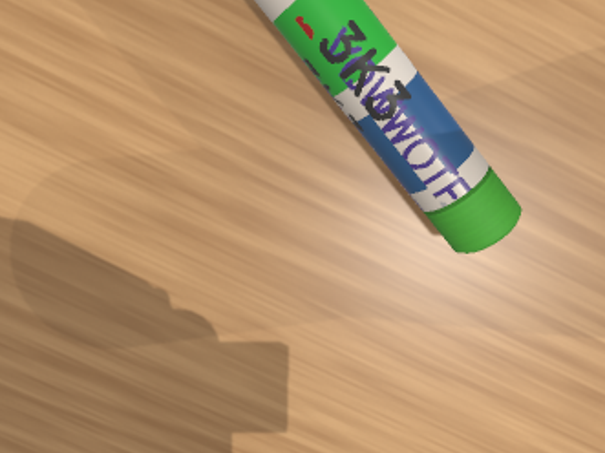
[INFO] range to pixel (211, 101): 134 mm
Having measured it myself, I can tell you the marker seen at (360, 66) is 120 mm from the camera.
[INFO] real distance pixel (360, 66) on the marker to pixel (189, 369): 80 mm
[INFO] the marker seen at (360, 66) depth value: 120 mm
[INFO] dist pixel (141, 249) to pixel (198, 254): 13 mm
